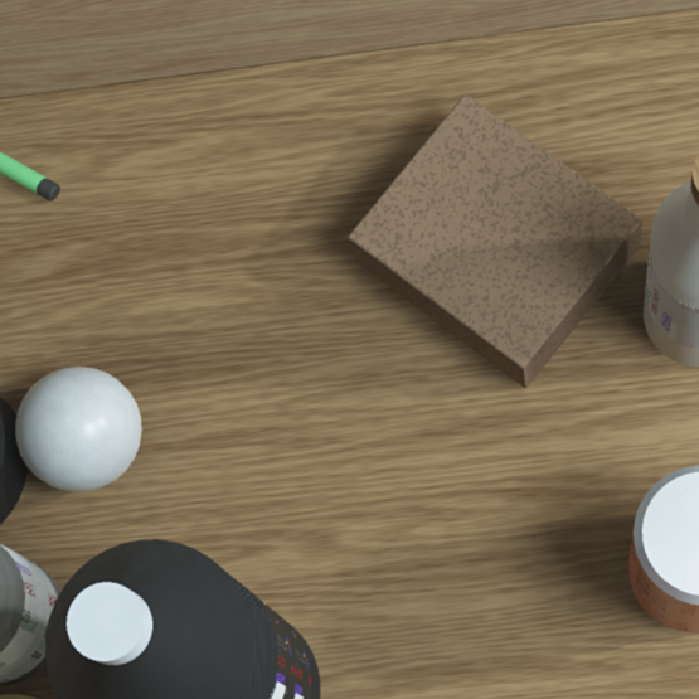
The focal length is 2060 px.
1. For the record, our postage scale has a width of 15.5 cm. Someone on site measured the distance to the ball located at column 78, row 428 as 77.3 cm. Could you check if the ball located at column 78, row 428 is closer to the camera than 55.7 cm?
no
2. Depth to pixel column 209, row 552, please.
approximately 80.4 cm
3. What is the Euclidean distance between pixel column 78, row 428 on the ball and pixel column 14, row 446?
approximately 4.1 cm
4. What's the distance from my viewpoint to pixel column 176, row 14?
approximately 159.4 cm
